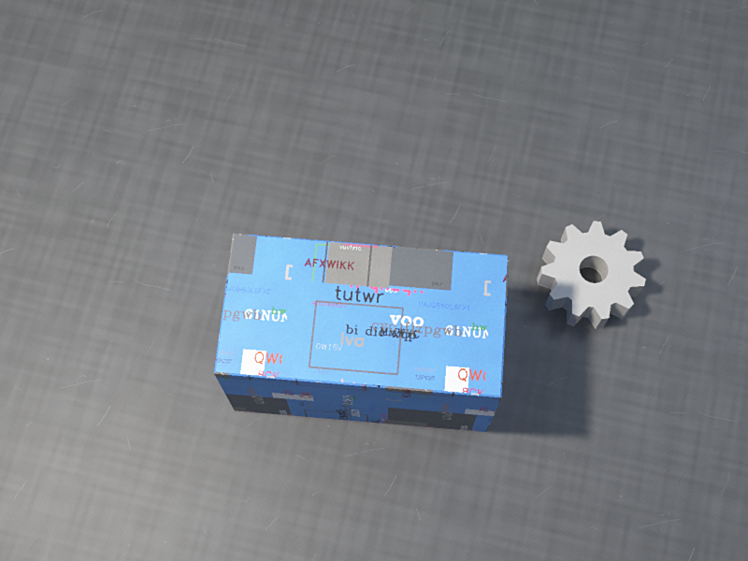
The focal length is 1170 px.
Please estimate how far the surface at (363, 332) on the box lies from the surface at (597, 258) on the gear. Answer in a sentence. Going straight from the surface at (363, 332) on the box to the surface at (597, 258) on the gear covers 0.148 m.
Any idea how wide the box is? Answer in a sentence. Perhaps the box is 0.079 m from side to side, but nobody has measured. Edge to edge, the box spans 0.128 m.
